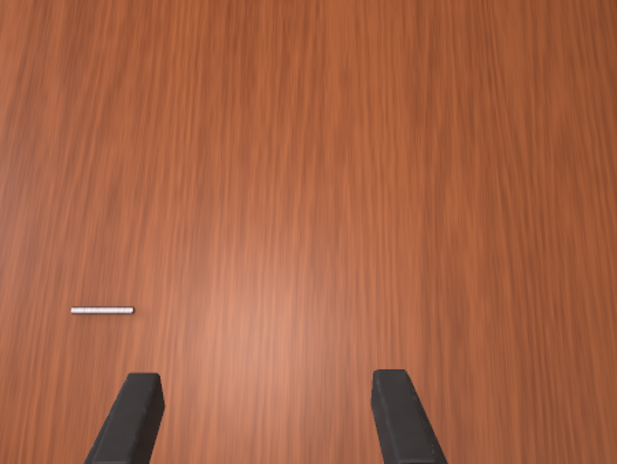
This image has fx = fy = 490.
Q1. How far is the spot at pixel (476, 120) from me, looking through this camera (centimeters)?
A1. 27.1 centimeters from the camera.

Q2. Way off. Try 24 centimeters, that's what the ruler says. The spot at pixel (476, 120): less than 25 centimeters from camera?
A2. Yes

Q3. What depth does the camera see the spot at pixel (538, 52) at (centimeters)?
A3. It's 24.9 centimeters away.

